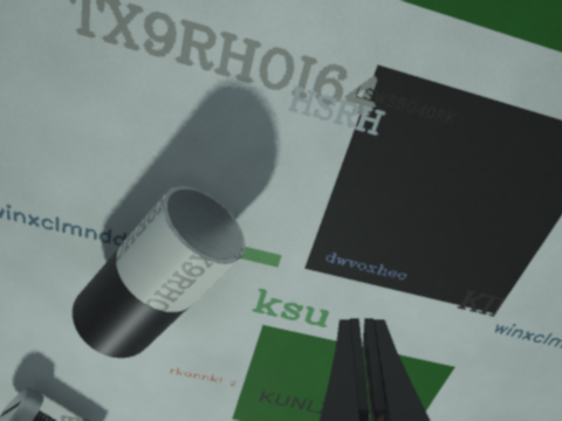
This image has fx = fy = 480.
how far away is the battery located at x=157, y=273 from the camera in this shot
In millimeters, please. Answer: 156 millimeters.
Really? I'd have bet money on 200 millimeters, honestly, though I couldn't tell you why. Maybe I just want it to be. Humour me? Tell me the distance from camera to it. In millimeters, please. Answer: 156 millimeters.
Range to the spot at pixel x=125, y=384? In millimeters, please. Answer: 237 millimeters.
